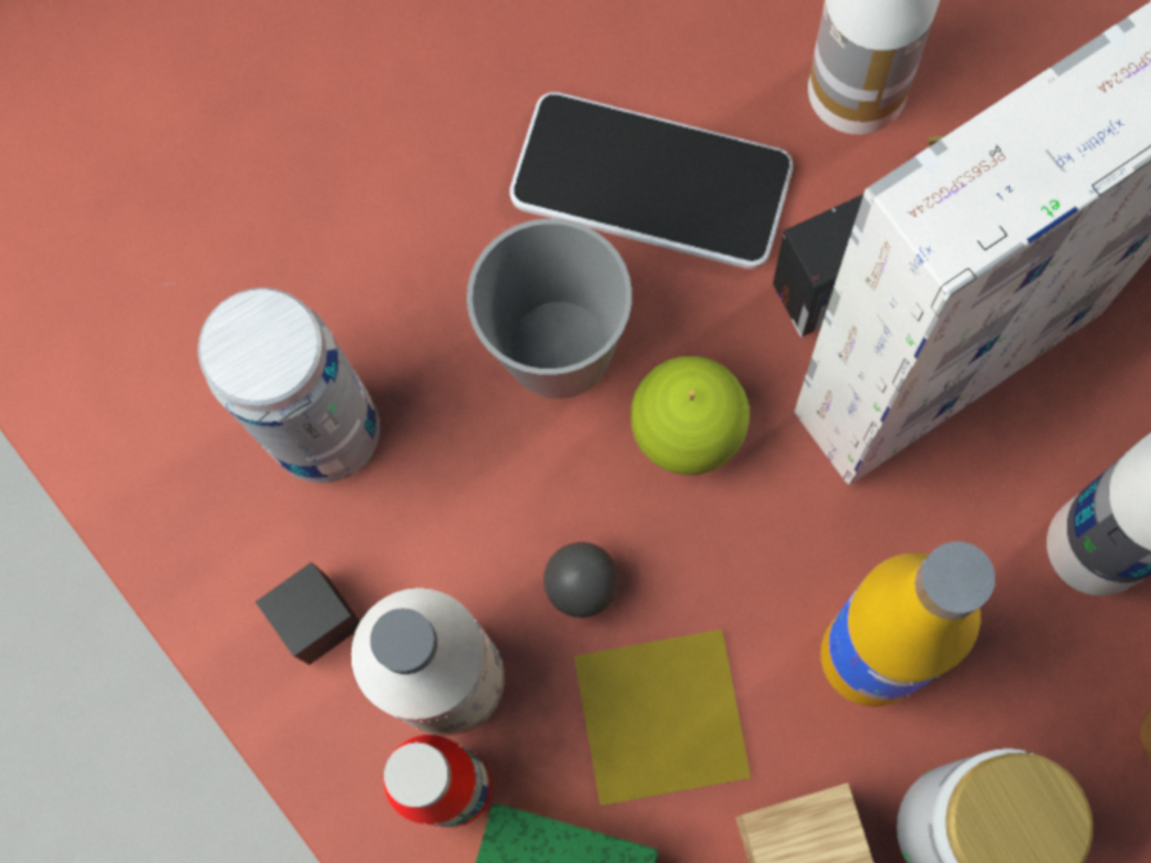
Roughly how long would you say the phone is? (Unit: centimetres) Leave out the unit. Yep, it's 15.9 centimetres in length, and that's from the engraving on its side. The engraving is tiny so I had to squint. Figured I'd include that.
15.9
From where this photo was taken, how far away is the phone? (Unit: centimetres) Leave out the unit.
85.8
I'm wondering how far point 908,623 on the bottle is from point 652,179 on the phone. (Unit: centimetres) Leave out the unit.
36.1
